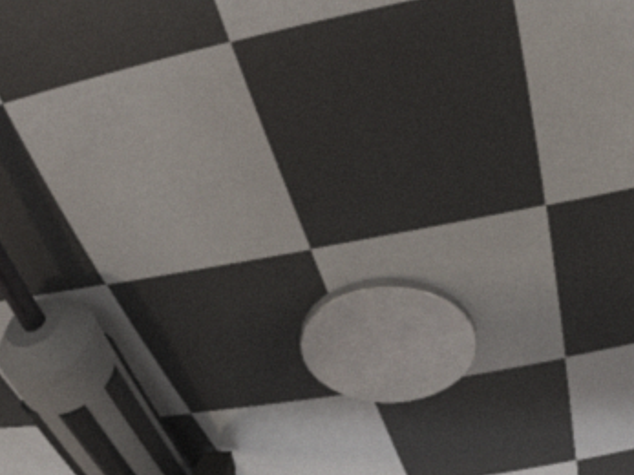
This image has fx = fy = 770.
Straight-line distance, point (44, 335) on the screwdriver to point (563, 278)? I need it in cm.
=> 6.6 cm.
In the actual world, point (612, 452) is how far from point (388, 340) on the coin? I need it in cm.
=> 5.1 cm.
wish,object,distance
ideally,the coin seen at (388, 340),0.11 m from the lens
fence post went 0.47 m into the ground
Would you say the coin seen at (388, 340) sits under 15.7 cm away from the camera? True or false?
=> True.
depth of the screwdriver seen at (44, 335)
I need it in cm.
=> 9.3 cm.
